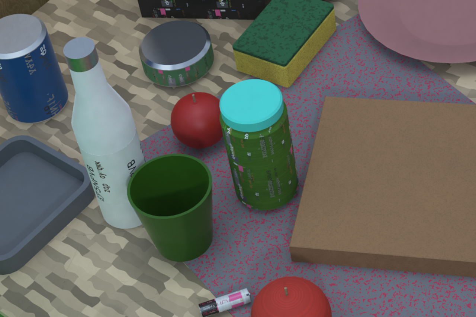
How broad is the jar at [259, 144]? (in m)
0.066 meters.
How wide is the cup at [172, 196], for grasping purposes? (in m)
0.078 meters.
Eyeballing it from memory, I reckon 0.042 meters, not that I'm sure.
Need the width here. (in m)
0.078 meters.
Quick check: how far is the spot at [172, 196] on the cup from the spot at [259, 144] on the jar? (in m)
0.123 meters.
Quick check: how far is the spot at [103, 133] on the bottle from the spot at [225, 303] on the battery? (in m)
0.202 meters.
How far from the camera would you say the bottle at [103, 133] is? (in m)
1.2 meters.
